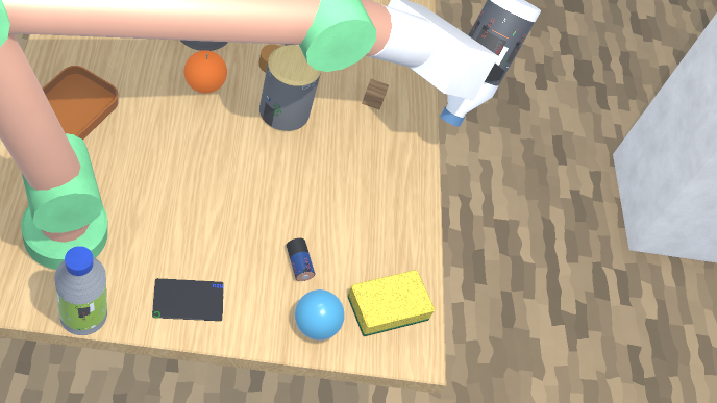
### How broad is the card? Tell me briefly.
The card has a width of 4.9cm.

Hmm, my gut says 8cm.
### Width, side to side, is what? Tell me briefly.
The card measures 4.9cm across.

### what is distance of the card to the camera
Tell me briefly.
The z-distance from the camera to the card is 112.5cm.

